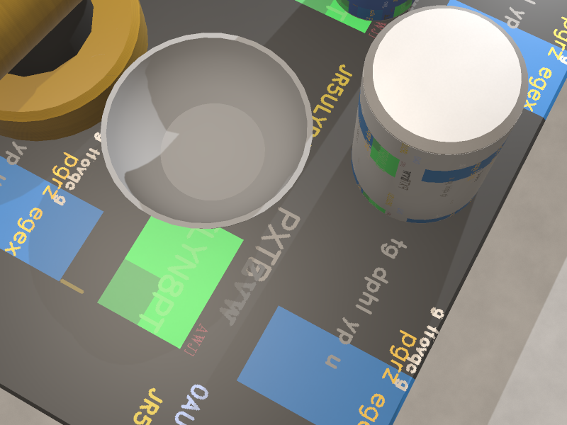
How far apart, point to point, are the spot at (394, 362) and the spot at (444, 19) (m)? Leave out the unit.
0.178
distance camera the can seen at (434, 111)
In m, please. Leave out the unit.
0.394
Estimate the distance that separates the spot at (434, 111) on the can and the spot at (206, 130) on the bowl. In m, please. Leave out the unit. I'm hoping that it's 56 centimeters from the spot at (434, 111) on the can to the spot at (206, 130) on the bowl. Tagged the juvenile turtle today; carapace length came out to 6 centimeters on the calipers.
0.159
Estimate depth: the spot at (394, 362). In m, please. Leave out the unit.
0.47
